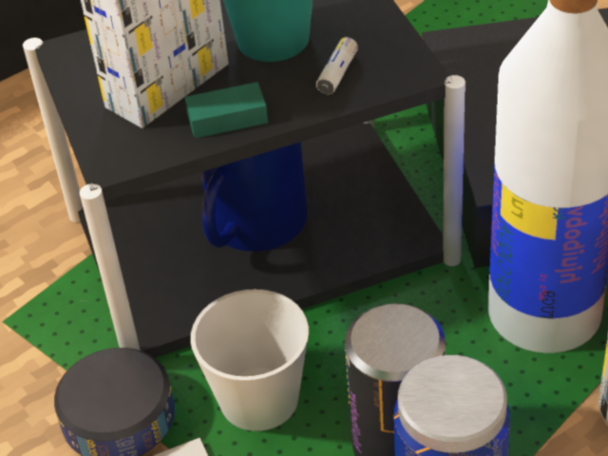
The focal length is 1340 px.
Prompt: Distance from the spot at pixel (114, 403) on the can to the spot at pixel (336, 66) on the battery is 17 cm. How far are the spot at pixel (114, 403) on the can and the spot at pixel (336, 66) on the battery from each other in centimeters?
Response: 17 cm

